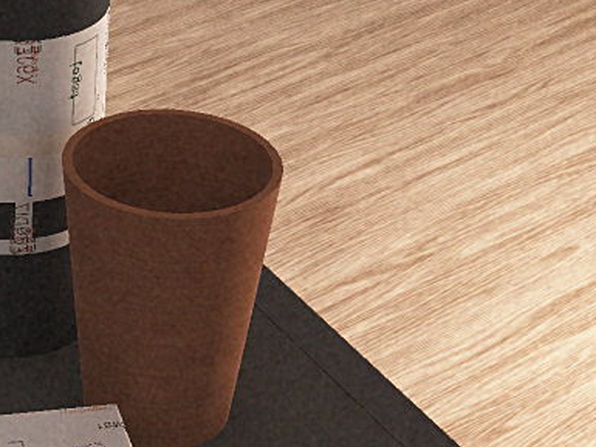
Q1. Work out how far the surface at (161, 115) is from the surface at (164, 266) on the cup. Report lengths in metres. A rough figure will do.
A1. 0.06 m

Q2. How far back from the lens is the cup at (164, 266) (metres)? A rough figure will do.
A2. 0.63 m

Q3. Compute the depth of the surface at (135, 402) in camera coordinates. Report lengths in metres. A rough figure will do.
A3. 0.66 m

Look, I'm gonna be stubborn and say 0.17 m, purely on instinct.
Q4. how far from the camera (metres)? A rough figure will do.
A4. 0.66 m

